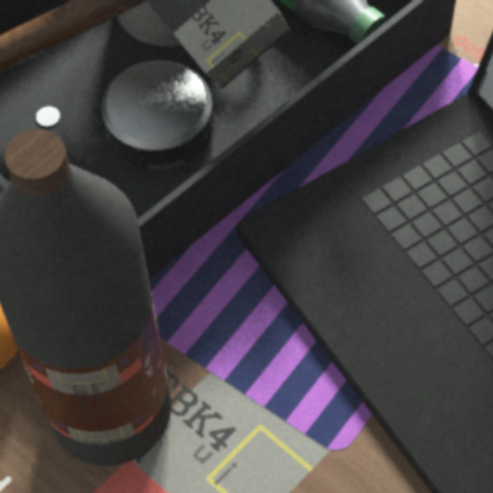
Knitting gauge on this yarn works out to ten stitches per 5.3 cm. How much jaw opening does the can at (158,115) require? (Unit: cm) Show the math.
Distance from the camera ≈ 99.7 cm
Opposite edges: (102, 115), (211, 115)
Size in pixels = 211 − 102 = 109 px
Focal length ≈ 1300 px
Actual size = distance from the camera × size in pixels ÷ focal length = 99.7 × 109 ÷ 1300 = 8.4 cm
